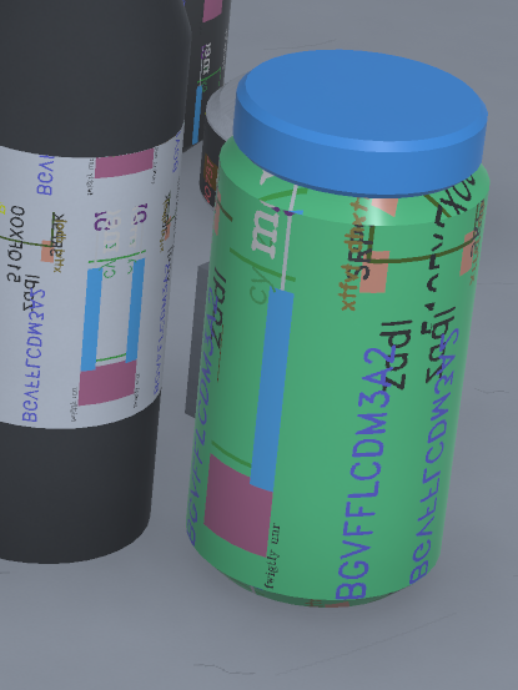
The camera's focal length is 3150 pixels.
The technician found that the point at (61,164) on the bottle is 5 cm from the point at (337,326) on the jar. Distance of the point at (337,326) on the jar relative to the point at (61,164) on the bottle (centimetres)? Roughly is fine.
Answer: 5
